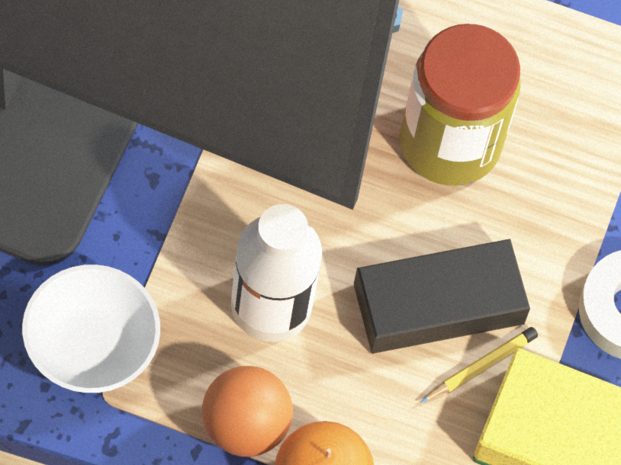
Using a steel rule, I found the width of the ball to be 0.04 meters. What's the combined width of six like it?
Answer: That would be 0.24 meters.
